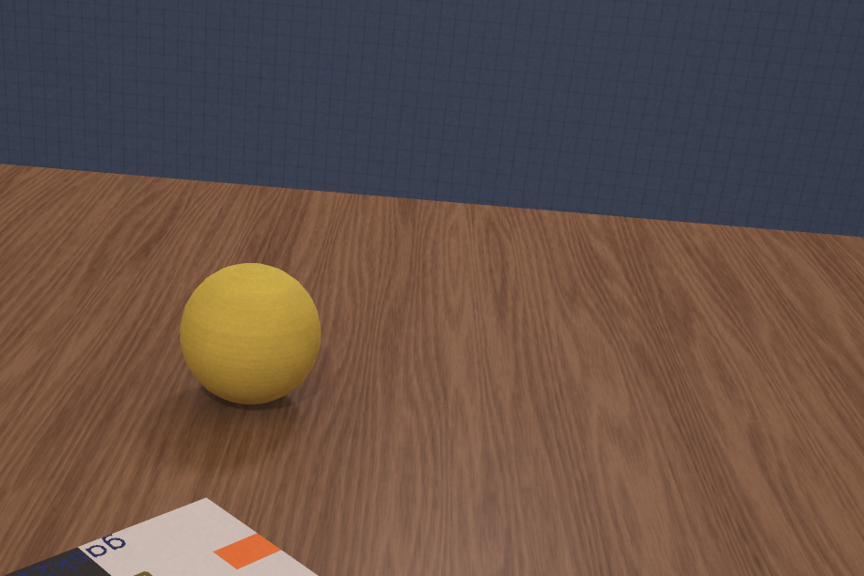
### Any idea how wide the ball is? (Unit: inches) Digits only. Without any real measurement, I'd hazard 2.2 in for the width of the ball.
1.6

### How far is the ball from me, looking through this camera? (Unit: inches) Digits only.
13.1

